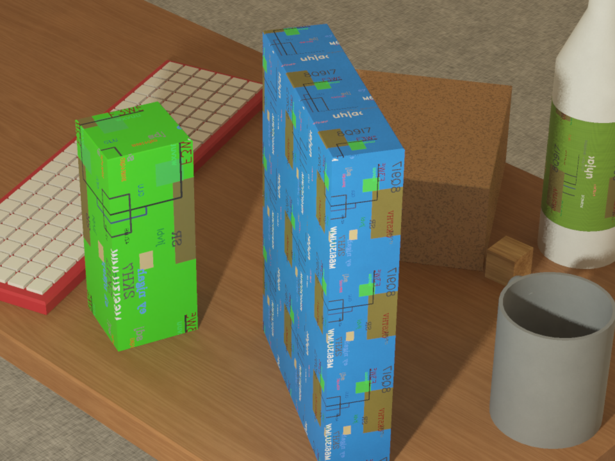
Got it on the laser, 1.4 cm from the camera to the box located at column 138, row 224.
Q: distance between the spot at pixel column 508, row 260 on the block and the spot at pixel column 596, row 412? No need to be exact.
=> around 0.2 m
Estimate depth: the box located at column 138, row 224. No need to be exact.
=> Roughly 1.4 m. The 1.4 cm figure must have the wrong number or unit.
